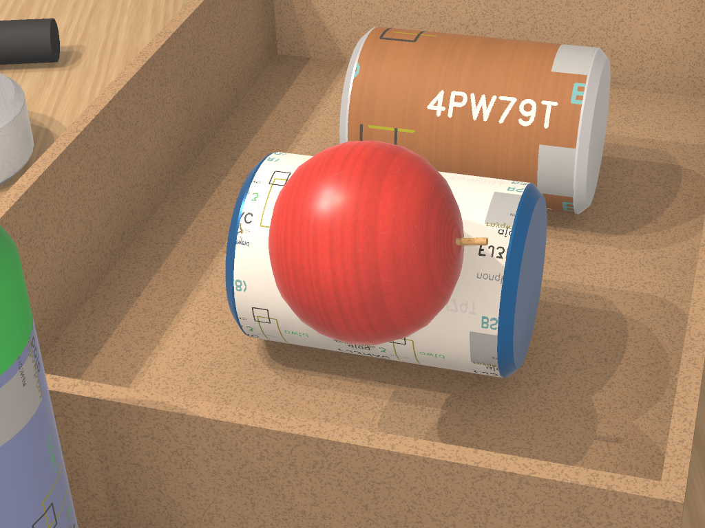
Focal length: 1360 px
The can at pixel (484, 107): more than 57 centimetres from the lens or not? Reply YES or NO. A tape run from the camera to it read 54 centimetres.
NO
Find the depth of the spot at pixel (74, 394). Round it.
39 centimetres
